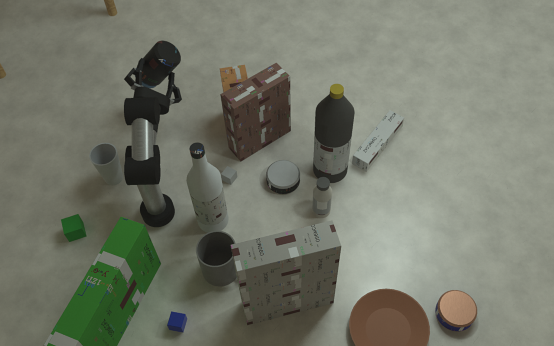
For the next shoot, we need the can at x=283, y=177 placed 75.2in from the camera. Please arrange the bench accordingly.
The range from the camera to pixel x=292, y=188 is 60.9in.
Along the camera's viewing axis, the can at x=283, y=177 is 60.9in out.
